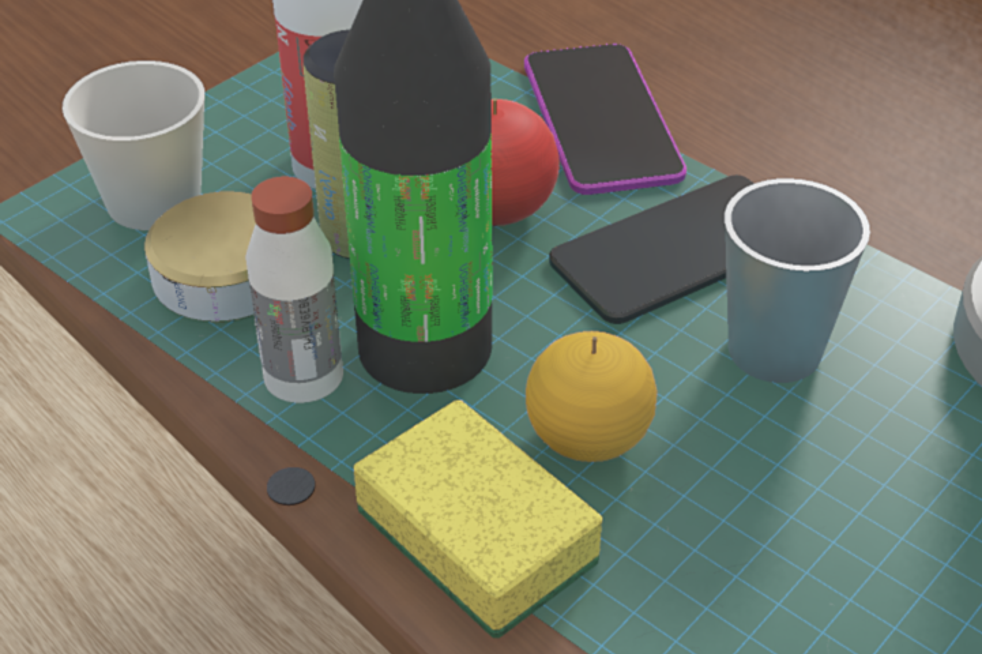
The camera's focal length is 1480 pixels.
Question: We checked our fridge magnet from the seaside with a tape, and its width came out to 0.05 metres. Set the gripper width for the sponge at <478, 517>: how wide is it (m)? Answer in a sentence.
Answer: Width-wise, the sponge at <478, 517> comes in at 0.08 metres.

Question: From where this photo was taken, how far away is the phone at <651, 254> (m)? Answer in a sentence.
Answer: The camera sees the phone at <651, 254> at a depth of 0.89 metres.

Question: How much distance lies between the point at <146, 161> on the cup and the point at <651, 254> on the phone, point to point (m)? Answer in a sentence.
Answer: The distance from the point at <146, 161> on the cup to the point at <651, 254> on the phone is 0.3 metres.

